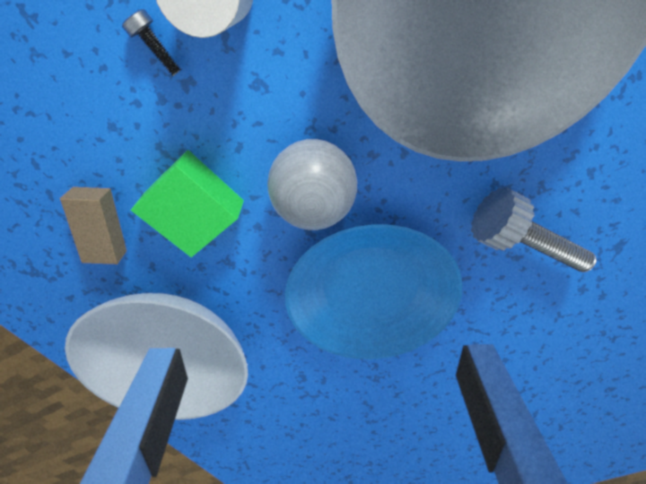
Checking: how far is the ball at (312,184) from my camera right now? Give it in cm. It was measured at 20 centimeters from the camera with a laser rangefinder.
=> 20
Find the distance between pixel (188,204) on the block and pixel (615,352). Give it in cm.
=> 34.9
